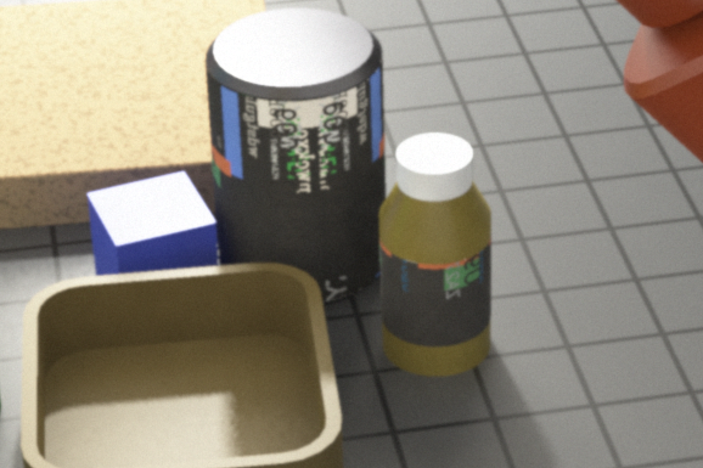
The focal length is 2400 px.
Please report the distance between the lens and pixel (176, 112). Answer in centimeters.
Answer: 111.7
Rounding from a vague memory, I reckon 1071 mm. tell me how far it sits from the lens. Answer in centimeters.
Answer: 111.7
